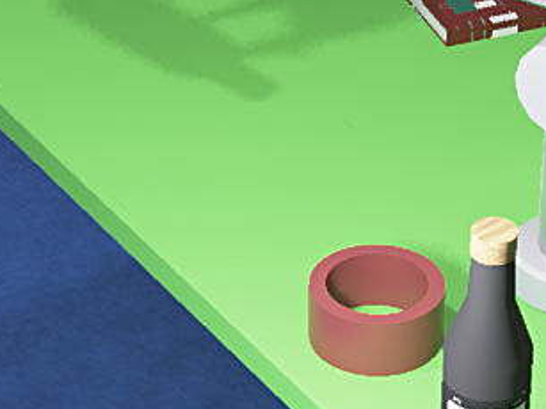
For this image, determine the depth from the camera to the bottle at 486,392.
187 centimeters.
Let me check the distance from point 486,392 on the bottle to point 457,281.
32 centimeters.
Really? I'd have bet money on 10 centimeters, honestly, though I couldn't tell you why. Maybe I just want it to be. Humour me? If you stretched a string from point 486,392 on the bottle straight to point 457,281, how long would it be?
32 centimeters.
